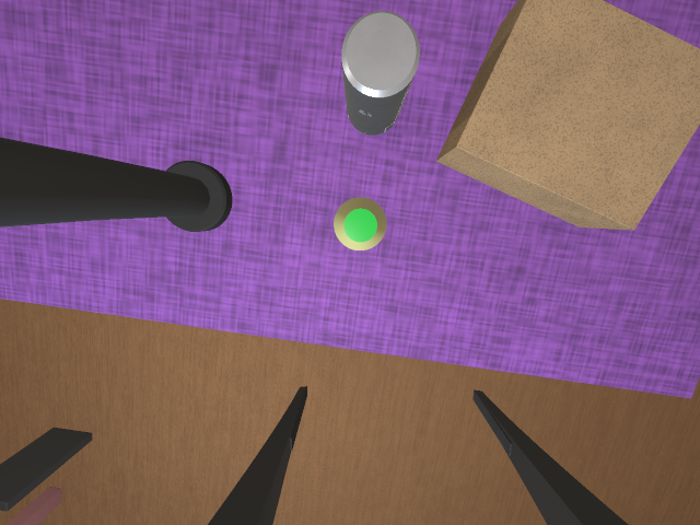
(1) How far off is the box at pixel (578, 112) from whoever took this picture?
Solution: 27.6 cm
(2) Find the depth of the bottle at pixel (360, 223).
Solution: 24.8 cm
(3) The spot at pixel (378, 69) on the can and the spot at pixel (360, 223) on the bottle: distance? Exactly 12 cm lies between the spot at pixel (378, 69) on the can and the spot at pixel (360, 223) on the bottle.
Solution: 12 cm
